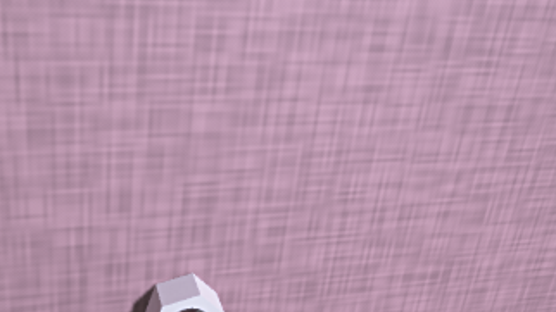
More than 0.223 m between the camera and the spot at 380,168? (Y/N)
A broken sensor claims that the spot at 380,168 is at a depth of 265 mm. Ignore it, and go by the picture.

N

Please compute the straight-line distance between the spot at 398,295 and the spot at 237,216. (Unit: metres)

0.058 m

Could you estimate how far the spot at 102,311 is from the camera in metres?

0.144 m

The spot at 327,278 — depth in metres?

0.165 m

